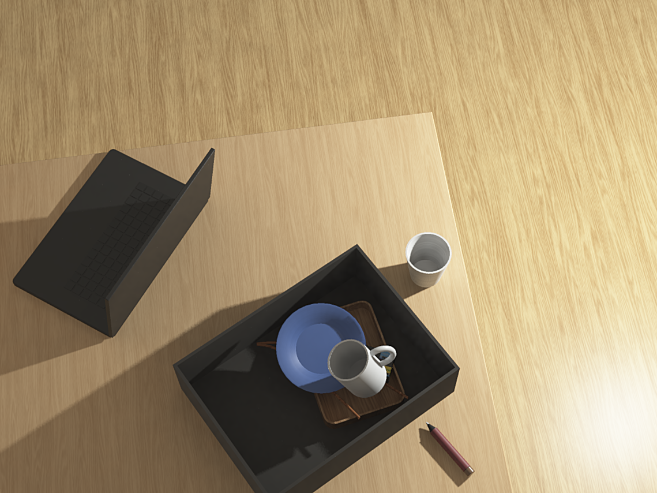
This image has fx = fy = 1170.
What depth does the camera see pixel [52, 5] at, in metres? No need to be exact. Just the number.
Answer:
3.4
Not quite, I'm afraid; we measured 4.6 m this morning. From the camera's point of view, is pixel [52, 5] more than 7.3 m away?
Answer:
Nope
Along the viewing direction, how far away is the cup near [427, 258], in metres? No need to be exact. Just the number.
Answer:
3.1
